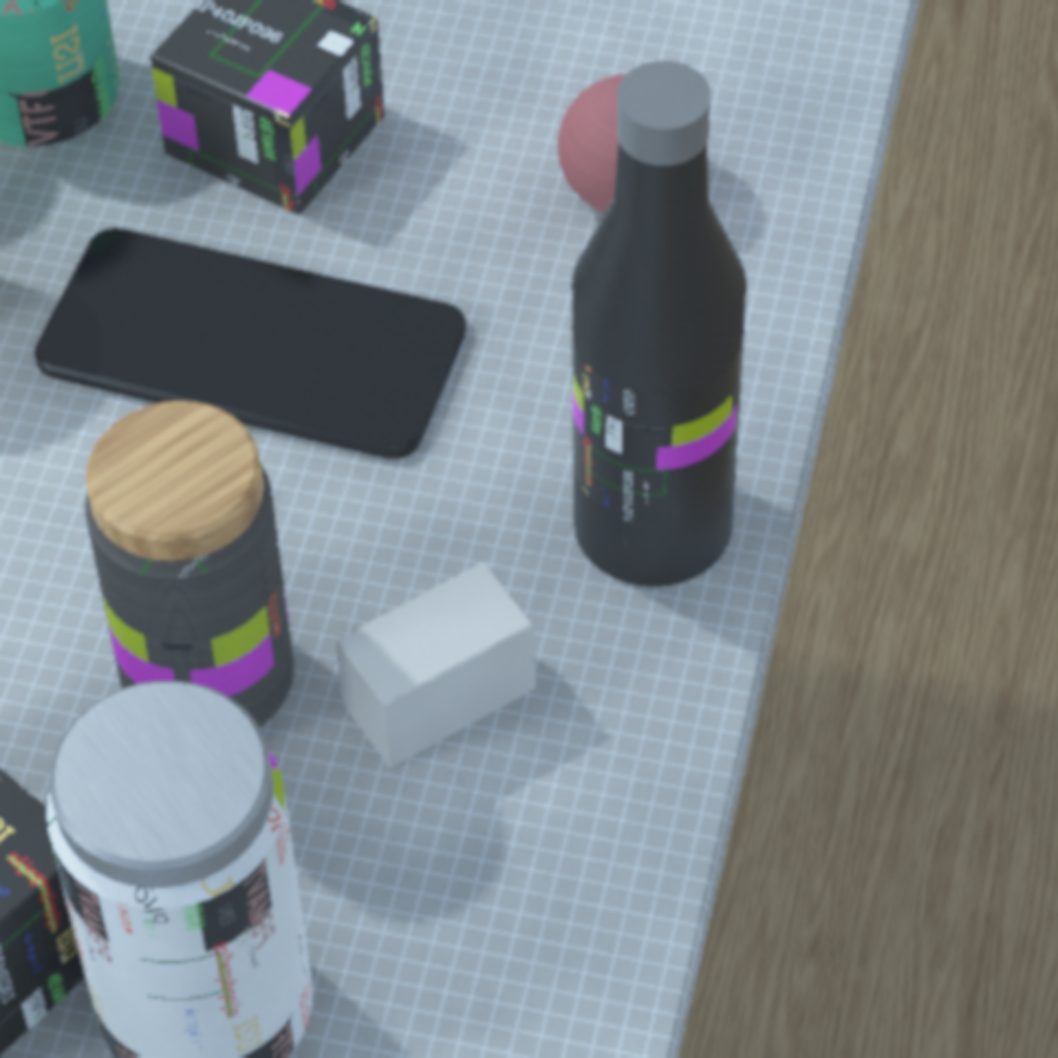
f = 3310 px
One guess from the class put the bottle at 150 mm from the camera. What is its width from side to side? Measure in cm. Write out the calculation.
Distance from the camera ≈ 112.6 cm
Edges: (571, 322), (743, 322)
Apparent size = 743 - 571 = 172 px
Actual size = distance from the camera × apparent size / focal length = 112.6 × 172 / 3310 = 5.9 cm
